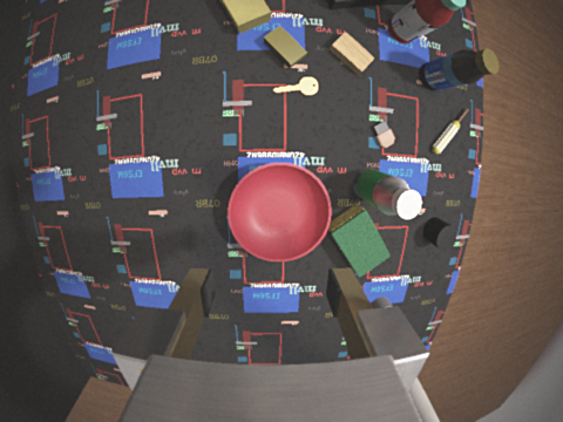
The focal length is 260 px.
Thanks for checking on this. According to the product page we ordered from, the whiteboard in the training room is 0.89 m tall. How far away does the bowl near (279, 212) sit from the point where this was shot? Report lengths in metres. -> 0.346
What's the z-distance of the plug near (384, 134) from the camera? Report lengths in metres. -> 0.319
